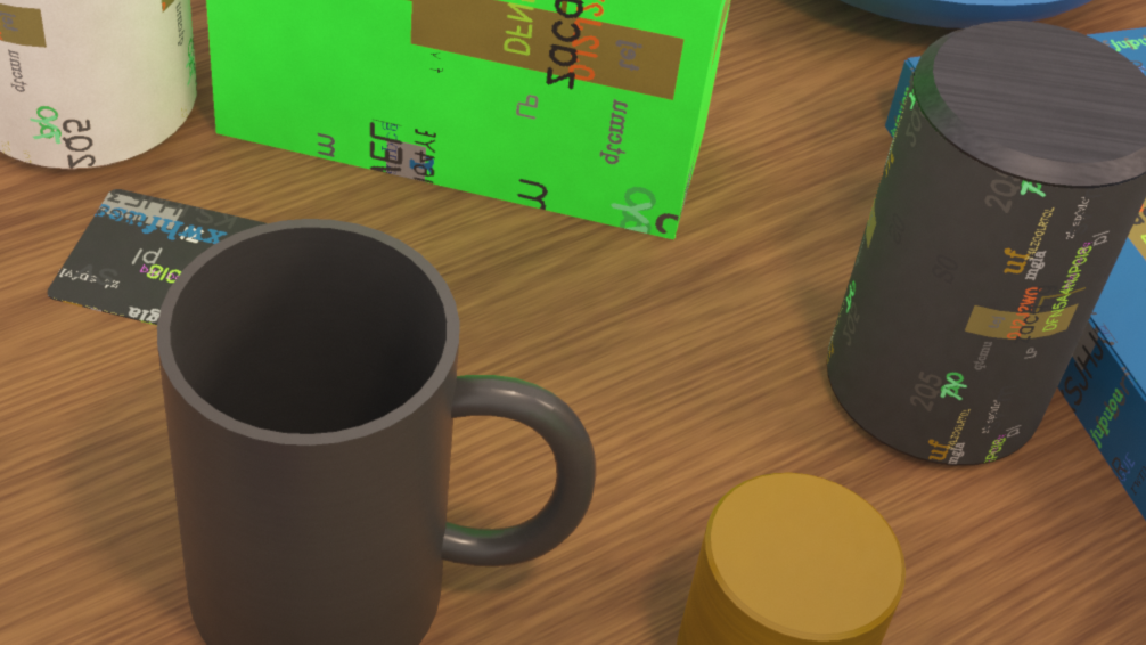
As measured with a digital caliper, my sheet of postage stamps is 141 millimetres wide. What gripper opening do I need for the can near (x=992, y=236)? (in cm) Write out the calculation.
Depth ~ 44.3 cm
Endpoints: (877, 189), (1100, 293)
Size in the image = sqrt((1100 - 877)**2 + (293 - 189)**2) = 246 px
Focal length ~ 1620 px
Real size = depth * size in the image / focal length = 44.3 * 246 / 1620 = 6.7 cm
